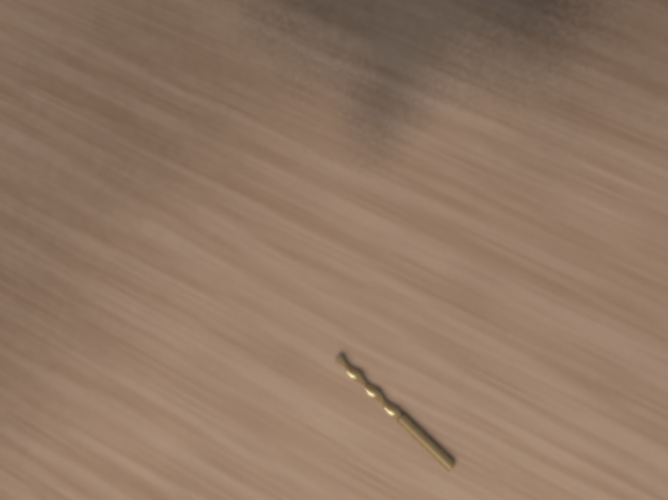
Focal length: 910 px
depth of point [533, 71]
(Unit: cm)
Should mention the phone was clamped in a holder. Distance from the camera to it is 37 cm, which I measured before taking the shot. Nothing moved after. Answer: 37 centimetres
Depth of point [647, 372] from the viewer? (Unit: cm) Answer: approx. 33 centimetres
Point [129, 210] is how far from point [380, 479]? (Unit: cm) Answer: approx. 14.9 centimetres
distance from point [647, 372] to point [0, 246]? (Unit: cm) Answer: approx. 25.9 centimetres
